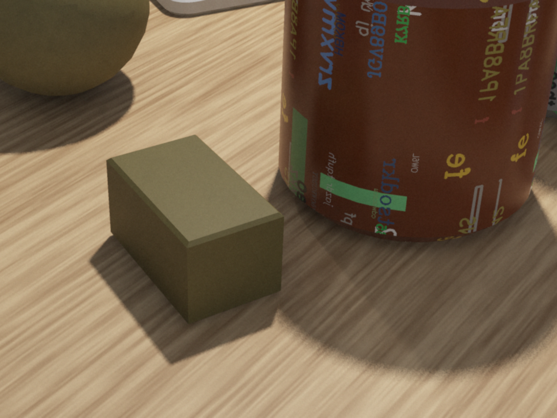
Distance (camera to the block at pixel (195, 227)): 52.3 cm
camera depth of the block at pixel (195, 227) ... 52.3 cm.
